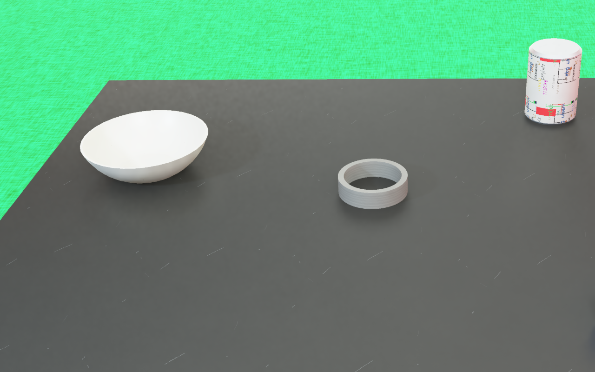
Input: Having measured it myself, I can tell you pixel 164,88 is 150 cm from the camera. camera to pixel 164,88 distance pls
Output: 150 cm
